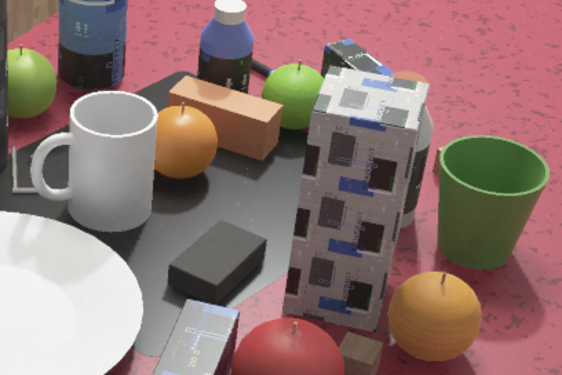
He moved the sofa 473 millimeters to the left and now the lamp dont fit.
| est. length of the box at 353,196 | 202 millimeters. |
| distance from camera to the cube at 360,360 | 1043 millimeters. |
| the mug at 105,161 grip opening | 102 millimeters. |
